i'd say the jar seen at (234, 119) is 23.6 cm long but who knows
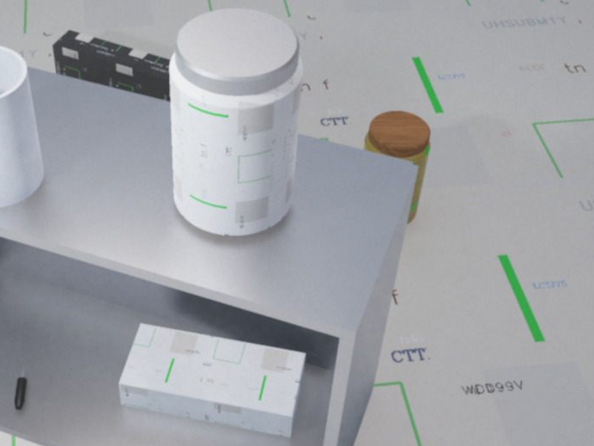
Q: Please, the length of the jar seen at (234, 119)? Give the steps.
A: Depth ≈ 68.5 cm
Opposite edges: (236, 9), (236, 235)
Size in the image = 235 - 9 = 226 px
Focal length ≈ 980 px
Actual size = depth · size in the image / focal length = 68.5 · 226 / 980 = 15.8 cm
